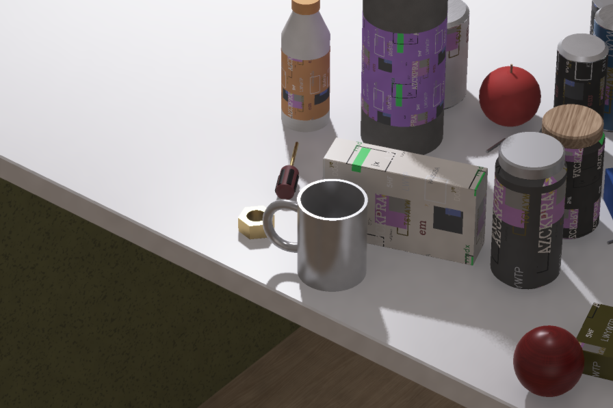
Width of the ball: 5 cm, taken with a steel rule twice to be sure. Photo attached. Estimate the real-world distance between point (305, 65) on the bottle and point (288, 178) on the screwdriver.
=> ~10 cm
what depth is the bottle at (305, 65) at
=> ~224 cm
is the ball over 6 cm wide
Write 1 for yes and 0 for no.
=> 0
